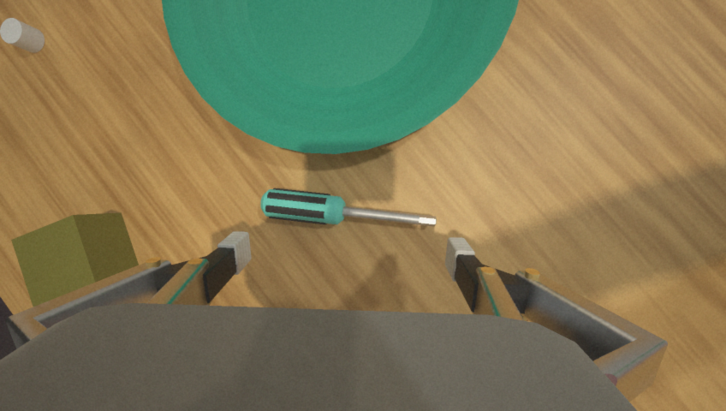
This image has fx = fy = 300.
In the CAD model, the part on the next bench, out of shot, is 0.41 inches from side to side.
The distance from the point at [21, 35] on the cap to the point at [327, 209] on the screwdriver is 9.7 inches.
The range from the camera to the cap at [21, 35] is 8.1 inches.
